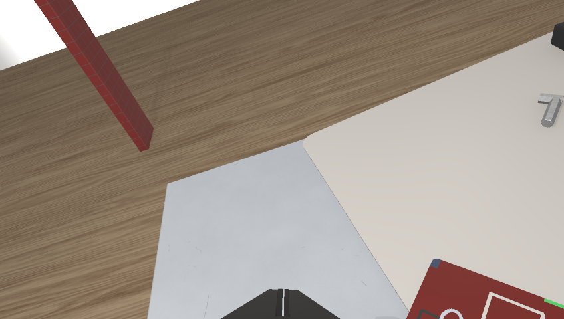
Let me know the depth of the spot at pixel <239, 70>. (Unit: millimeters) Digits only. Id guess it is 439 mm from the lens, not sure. 2311
